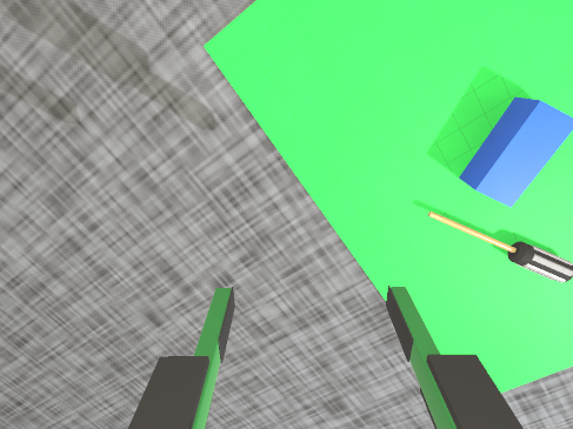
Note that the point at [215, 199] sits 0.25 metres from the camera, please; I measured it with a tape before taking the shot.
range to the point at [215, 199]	0.25 metres
